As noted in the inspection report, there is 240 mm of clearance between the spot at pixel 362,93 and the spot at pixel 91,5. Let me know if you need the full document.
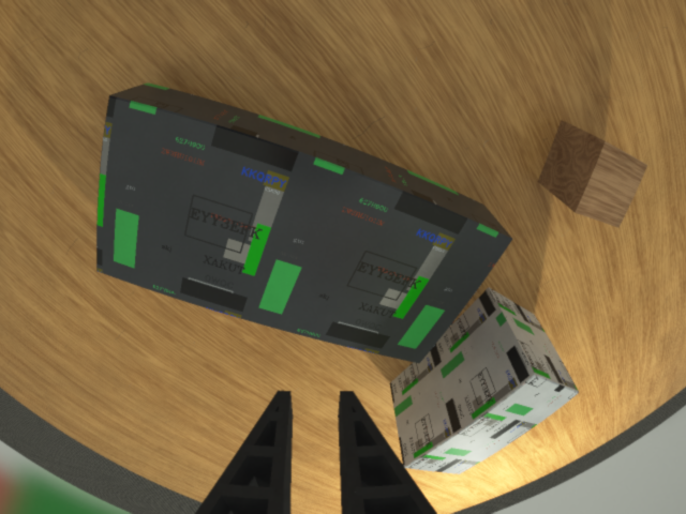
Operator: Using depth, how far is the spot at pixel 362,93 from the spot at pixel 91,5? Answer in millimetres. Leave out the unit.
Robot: 240
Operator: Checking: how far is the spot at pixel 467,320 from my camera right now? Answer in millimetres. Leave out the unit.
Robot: 375
